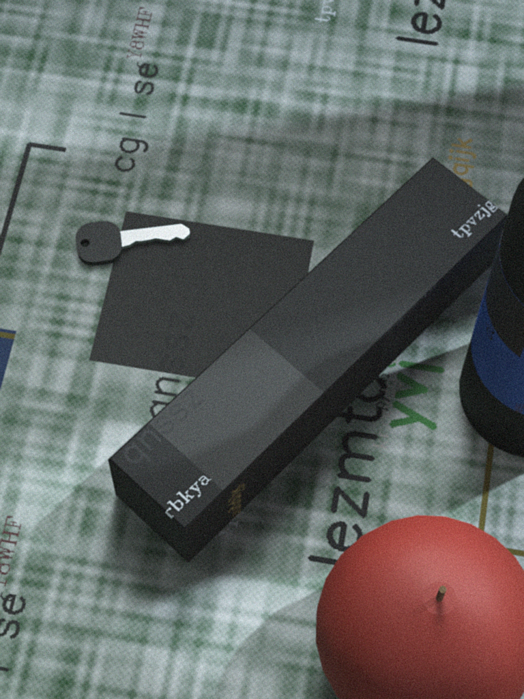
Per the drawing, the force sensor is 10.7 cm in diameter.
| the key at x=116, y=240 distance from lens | 67.1 cm |
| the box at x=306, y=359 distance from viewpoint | 60.6 cm |
